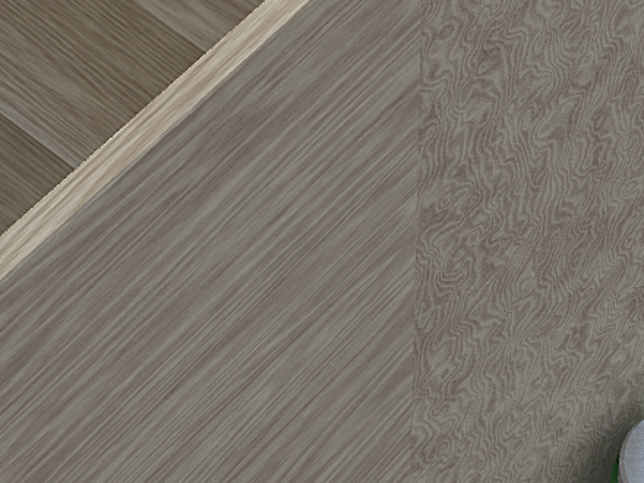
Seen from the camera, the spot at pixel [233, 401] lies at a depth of 1.159m.
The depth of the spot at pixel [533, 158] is 1.279m.
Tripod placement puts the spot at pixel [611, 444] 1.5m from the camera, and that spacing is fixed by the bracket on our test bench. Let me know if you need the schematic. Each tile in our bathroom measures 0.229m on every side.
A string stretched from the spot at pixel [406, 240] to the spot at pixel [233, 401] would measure 0.109m.
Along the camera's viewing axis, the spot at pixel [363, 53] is 1.102m out.
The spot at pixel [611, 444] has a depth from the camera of 1.5m.
